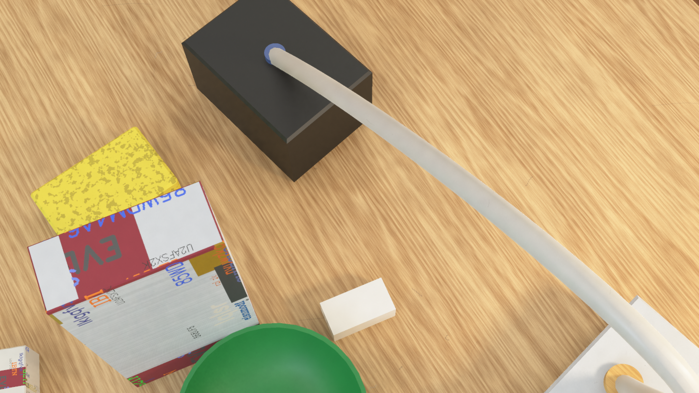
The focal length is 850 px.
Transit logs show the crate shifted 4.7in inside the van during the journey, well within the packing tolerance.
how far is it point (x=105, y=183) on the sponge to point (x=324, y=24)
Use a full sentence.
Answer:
In the real scene, point (x=105, y=183) on the sponge and point (x=324, y=24) are separated by 8.7in, point to point.
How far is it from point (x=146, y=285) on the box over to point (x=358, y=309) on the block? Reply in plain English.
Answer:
Straight-line distance, point (x=146, y=285) on the box to point (x=358, y=309) on the block: 7.3in.
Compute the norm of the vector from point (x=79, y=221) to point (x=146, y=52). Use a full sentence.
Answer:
Measured in 3D, the distance from point (x=79, y=221) to point (x=146, y=52) is 6.5in.
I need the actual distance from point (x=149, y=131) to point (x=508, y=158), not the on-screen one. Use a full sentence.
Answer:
As the crow flies, point (x=149, y=131) to point (x=508, y=158) is 10.9in.
